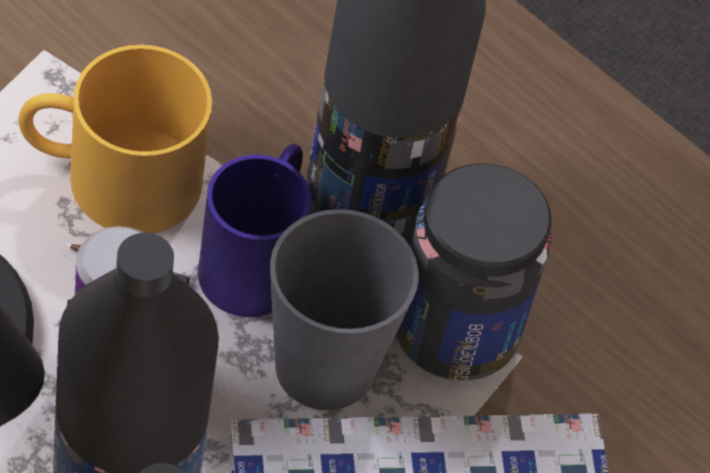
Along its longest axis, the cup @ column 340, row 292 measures 0.13 meters.
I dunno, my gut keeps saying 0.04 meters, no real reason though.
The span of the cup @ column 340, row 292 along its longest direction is 0.13 meters.
